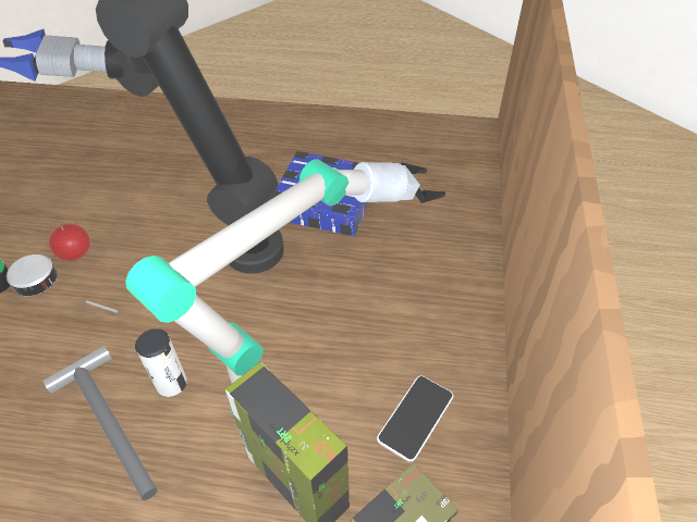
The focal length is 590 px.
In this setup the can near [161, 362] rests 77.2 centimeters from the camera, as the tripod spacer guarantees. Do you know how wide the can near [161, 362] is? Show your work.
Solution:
Distance = 77.2 cm (given)
Opposite edges: (146, 370), (177, 355)
Size in the image = √((177 - 146)² + (370 - 355)²) = 34 px
Physical size = distance · size in the image / focal length = 77.2 · 34 / 590 = 4.4 cm
